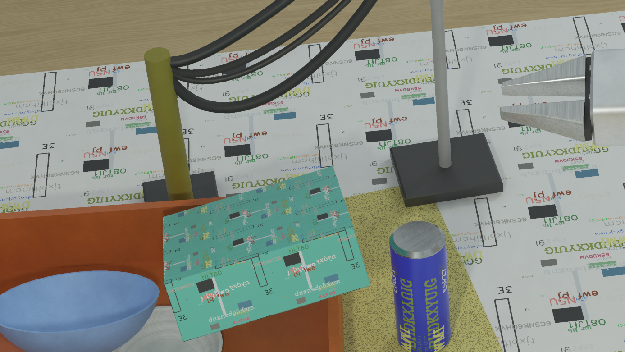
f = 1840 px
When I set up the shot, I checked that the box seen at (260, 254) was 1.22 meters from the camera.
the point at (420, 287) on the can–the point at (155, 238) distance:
0.24 meters
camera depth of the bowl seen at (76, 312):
1.37 meters
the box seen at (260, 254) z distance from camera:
1.22 meters
